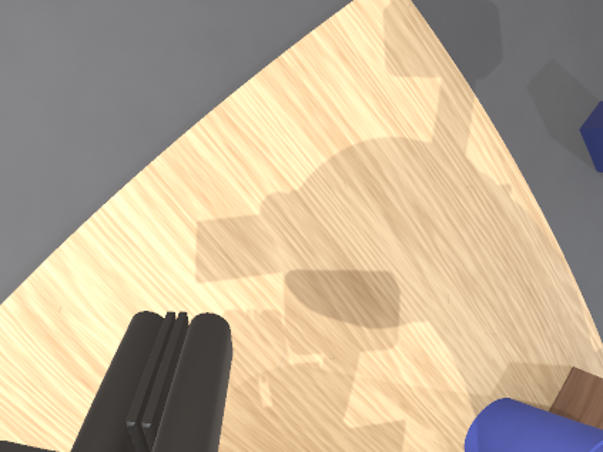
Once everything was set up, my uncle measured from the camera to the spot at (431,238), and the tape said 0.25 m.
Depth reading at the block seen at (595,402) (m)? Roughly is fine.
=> That's 0.28 m.
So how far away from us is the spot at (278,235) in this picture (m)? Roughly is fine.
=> 0.22 m.
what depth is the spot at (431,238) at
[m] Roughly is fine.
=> Depth: 0.25 m.
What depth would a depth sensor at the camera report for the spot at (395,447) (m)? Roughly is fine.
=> The camera is 0.26 m from the spot at (395,447).
